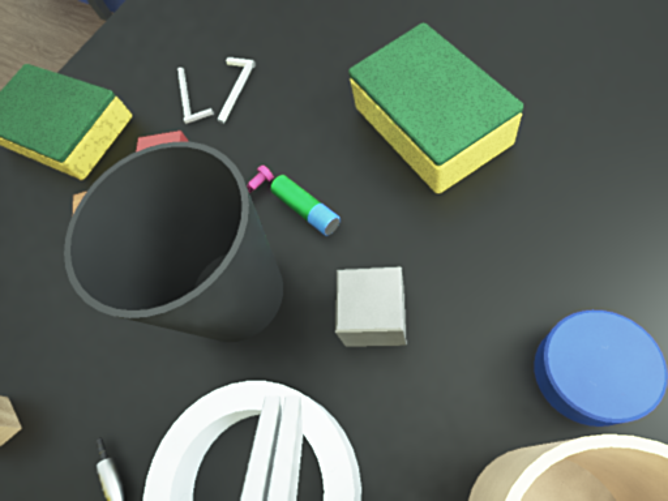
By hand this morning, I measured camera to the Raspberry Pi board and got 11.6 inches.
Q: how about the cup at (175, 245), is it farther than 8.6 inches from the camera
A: Yes
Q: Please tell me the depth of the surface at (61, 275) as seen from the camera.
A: 12.5 inches
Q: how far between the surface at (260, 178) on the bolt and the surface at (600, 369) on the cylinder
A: 8.8 inches
